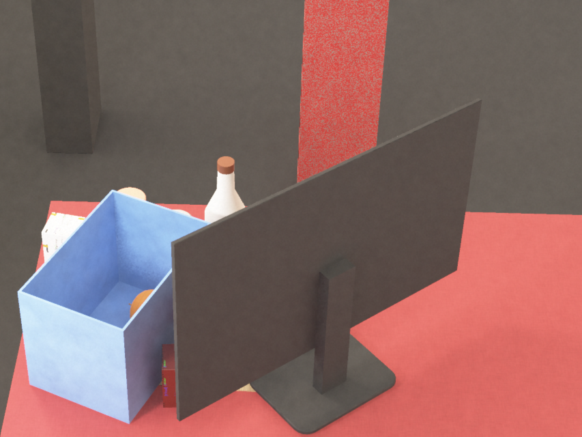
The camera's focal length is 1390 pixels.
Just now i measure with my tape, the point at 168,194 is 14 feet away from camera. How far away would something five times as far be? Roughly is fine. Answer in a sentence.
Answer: Going by the figure you gave, it's 70 feet.
